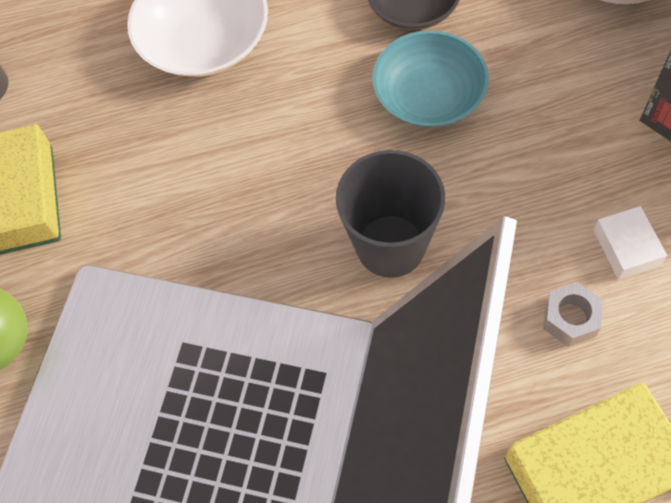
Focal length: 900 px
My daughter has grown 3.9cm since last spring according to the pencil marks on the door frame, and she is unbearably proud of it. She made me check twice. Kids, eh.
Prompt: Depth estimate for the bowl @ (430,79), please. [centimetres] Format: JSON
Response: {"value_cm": 77.2}

